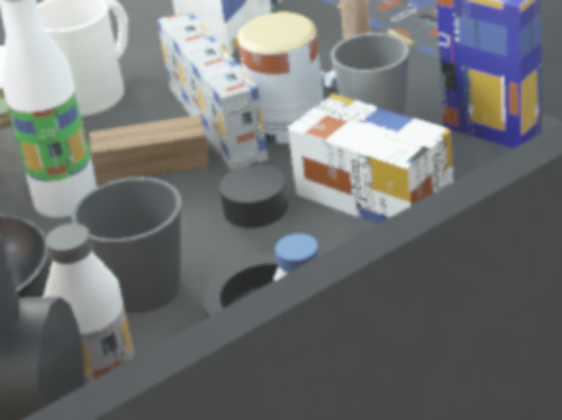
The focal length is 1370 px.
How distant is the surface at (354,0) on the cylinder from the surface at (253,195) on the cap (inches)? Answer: 12.4
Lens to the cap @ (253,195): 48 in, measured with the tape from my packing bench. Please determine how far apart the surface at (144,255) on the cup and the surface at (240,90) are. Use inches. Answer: 9
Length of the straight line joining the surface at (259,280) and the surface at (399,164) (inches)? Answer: 6
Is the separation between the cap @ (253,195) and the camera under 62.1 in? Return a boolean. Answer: true
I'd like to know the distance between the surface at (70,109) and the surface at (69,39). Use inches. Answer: 6.5
